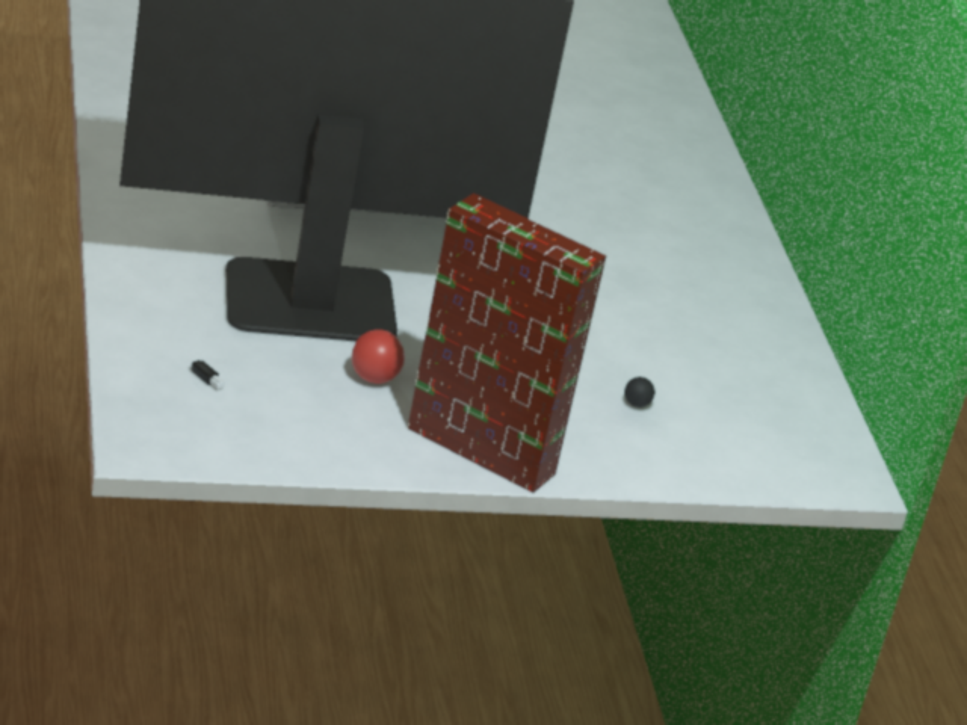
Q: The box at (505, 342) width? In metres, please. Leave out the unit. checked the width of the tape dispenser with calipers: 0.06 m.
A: 0.19
